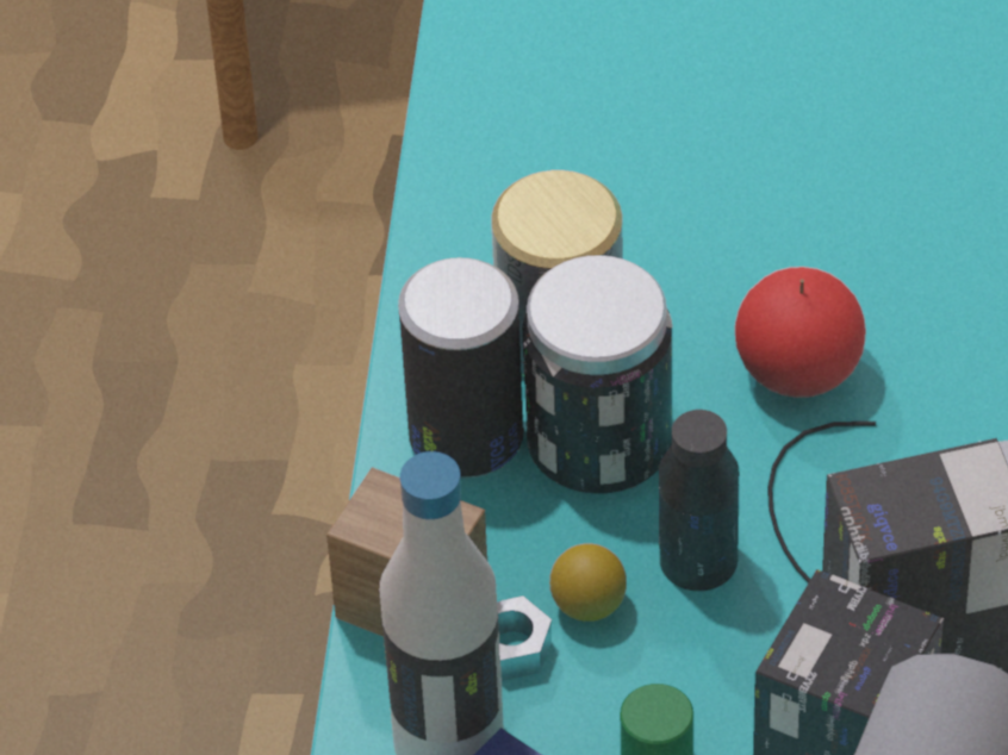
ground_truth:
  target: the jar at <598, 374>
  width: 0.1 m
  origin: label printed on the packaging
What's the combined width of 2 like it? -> 0.2 m
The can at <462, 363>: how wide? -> 0.08 m
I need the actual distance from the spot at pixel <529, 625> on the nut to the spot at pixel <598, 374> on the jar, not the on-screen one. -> 0.18 m
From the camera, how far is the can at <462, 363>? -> 2.86 m
